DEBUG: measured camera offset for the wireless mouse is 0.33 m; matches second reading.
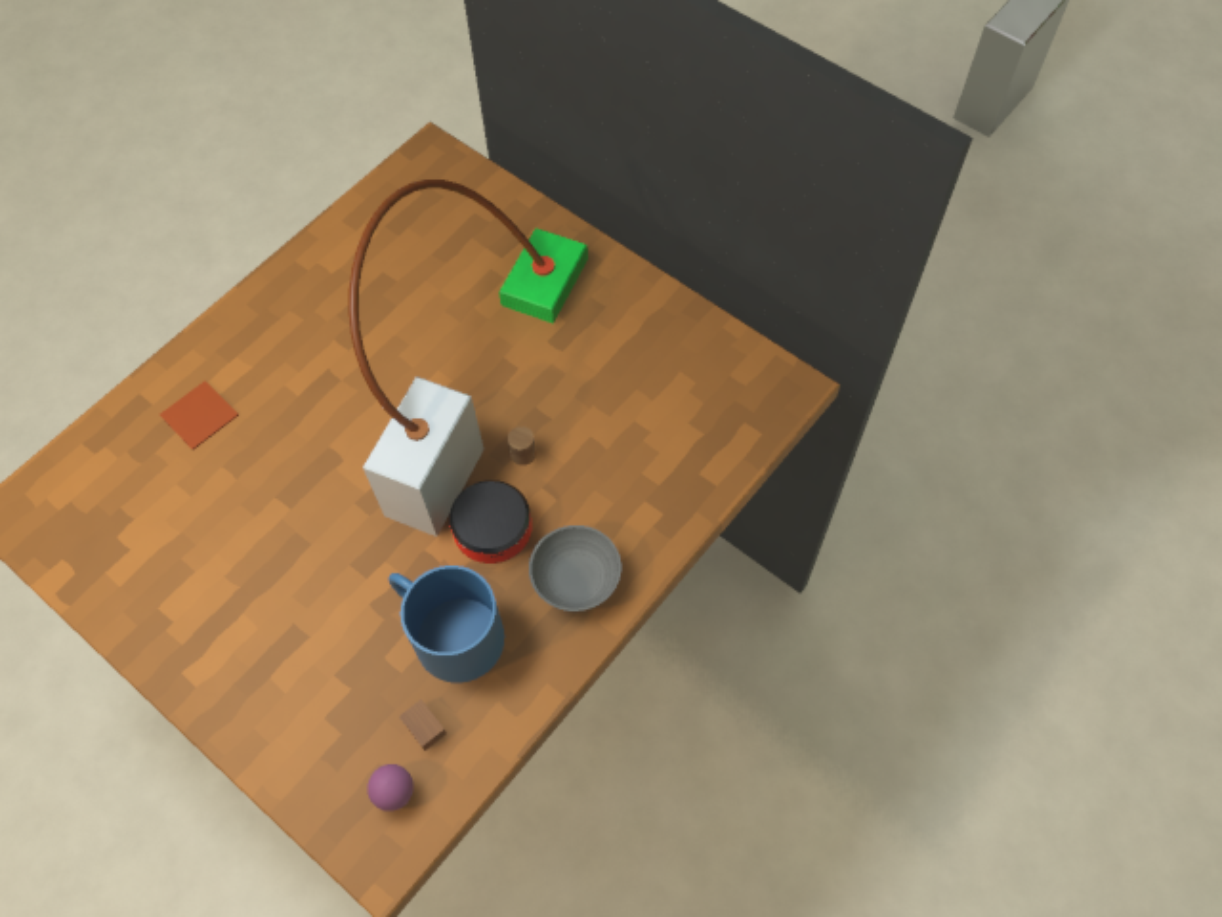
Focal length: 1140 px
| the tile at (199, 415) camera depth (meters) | 1.288 |
